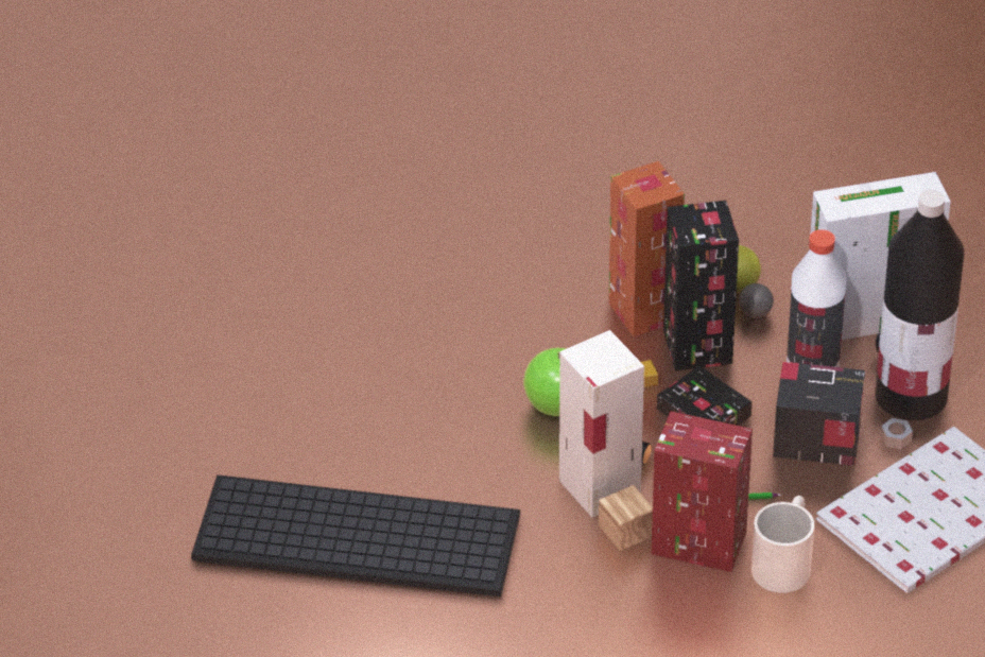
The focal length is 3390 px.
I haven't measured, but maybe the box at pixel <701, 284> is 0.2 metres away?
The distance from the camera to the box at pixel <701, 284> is 4 metres.
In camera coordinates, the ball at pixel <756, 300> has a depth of 4.1 metres.
